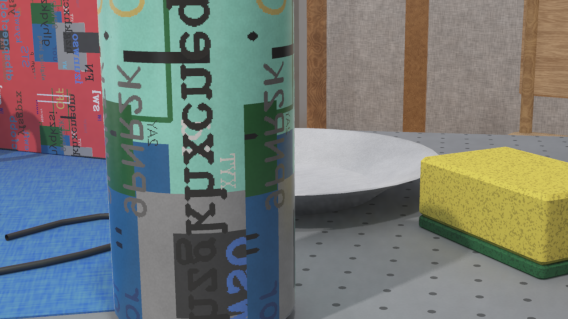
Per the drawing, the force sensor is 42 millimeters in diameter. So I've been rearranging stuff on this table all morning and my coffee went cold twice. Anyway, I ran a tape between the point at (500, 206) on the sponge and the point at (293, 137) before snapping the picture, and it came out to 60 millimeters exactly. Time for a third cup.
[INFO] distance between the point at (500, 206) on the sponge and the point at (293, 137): 60 millimeters
